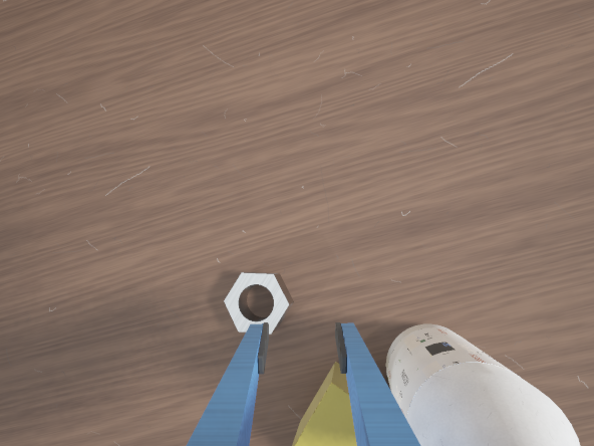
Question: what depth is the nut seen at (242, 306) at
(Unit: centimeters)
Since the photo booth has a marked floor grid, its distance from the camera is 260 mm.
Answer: 26 cm

